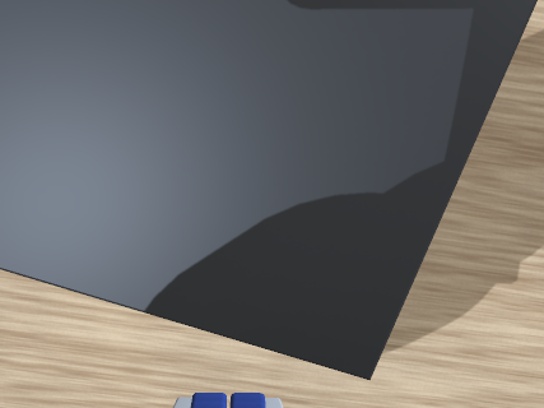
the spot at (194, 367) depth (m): 0.17
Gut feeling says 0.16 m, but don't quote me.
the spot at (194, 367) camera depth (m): 0.17
